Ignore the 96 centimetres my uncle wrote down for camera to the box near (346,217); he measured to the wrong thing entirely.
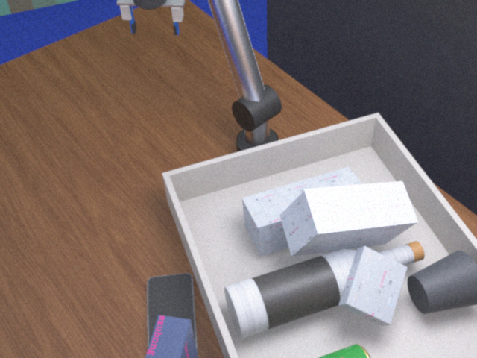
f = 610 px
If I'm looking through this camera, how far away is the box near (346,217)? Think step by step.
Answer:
Physical span ≈ 18.9 cm
Edges: (283, 225), (412, 208)
Apparent span = sqrt((412 - 283)^2 + (225 - 208)^2) = 130 px
Depth = focal length * physical span / apparent span = 610 * 18.9 / 130 = 88.7 cm
